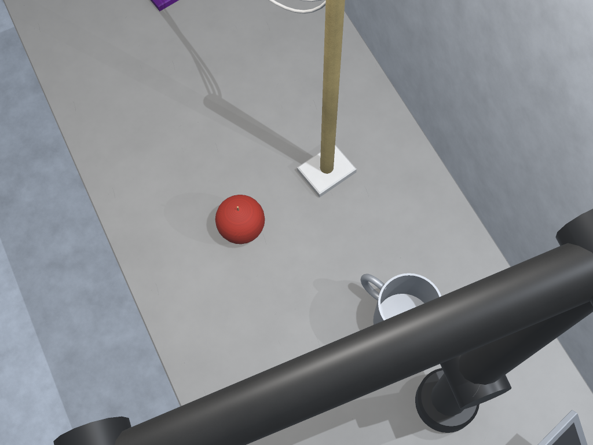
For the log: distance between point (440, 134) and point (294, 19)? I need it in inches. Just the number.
19.1

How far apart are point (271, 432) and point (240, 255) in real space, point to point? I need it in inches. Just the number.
22.2

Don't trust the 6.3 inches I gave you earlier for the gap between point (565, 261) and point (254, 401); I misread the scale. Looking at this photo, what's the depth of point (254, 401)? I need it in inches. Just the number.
23.7

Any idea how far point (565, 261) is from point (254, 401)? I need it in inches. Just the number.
10.2

